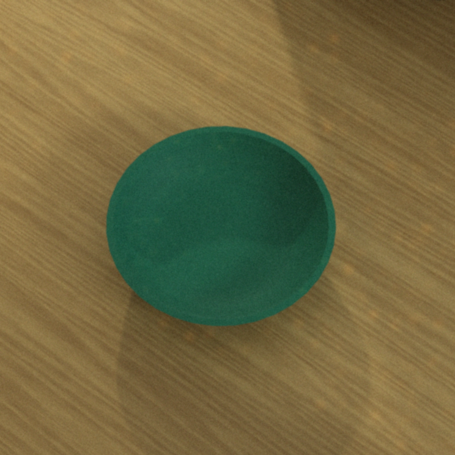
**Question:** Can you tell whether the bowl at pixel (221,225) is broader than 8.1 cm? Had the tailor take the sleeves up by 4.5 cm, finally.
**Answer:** yep

